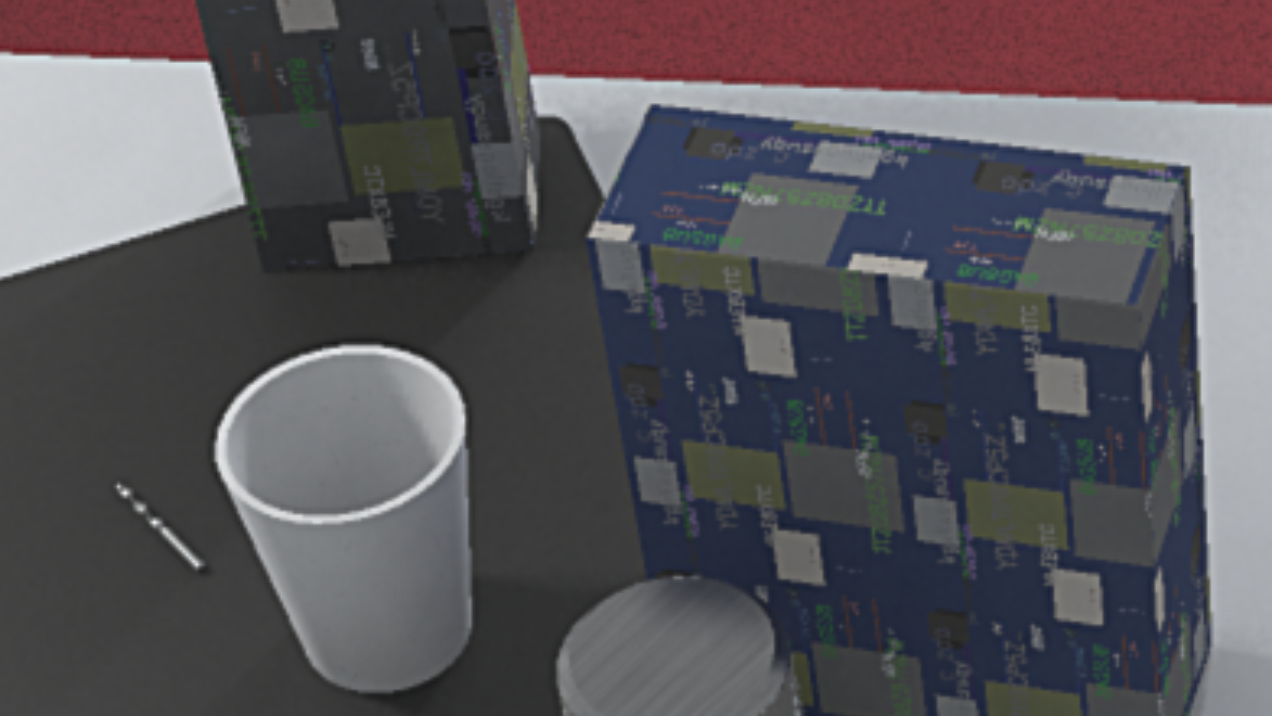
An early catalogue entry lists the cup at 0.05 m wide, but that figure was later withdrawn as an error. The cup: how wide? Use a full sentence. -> The cup has a width of 0.07 m.
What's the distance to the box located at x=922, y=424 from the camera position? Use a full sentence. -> The depth of the box located at x=922, y=424 is 1.31 m.
